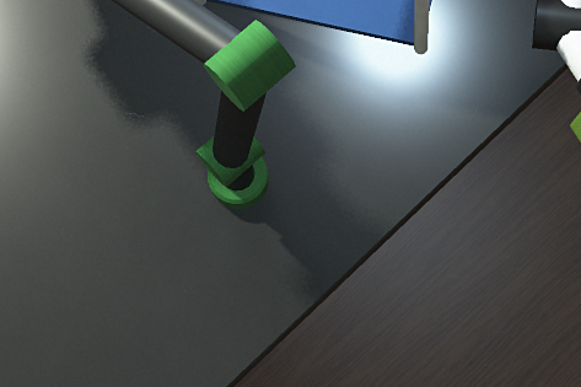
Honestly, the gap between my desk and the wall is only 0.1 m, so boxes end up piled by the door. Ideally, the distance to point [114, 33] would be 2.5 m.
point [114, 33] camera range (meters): 2.6
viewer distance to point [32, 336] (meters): 2.6
